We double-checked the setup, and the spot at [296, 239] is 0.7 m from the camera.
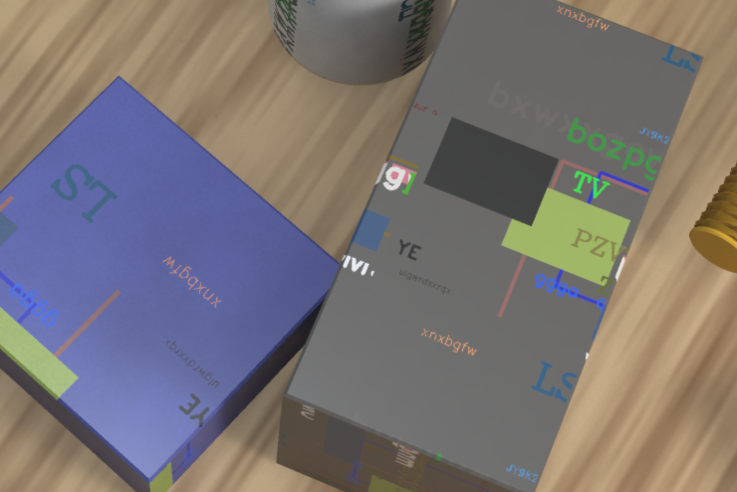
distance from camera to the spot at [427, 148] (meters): 0.661
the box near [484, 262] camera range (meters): 0.649
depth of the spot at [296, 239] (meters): 0.7
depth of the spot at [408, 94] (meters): 0.757
